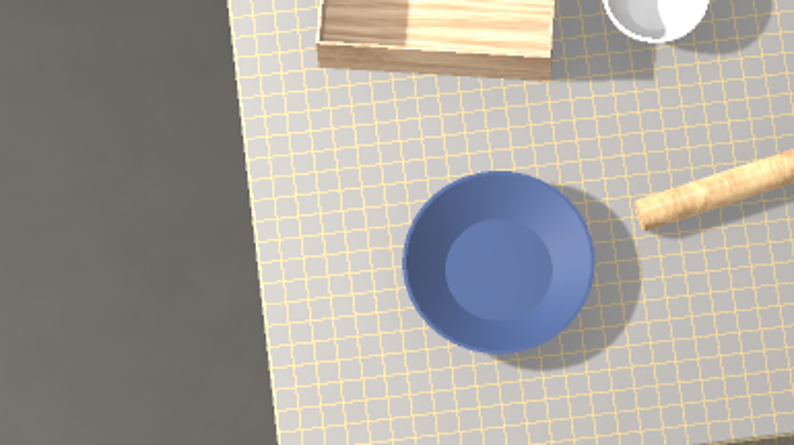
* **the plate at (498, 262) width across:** 0.5 ft
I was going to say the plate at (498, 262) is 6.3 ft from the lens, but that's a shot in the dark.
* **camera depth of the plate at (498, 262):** 11.5 ft
